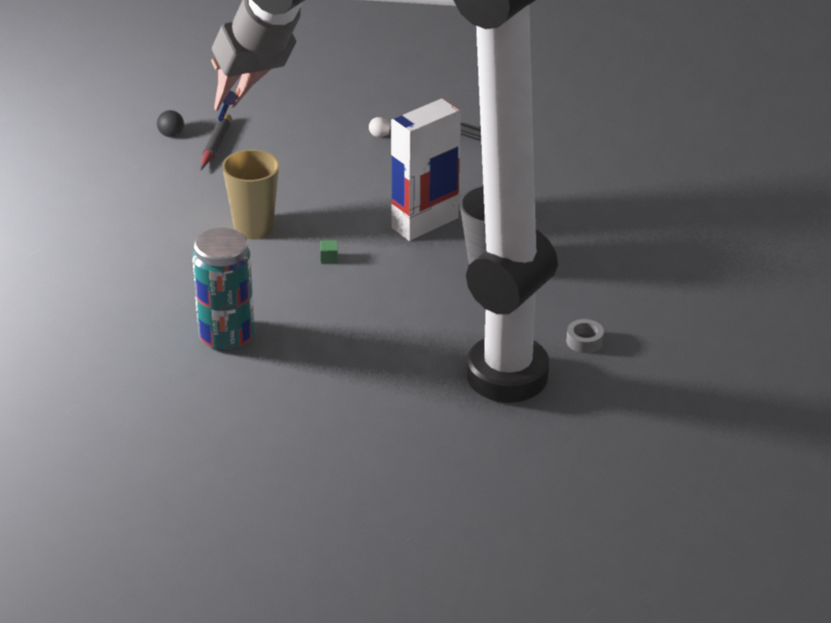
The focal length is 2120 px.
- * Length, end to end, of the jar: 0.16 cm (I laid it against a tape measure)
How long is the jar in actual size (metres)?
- I think there's been a mix-up: it looks like 0.16 m, not 0.16 cm.
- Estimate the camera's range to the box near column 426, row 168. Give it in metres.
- 2.89 m.
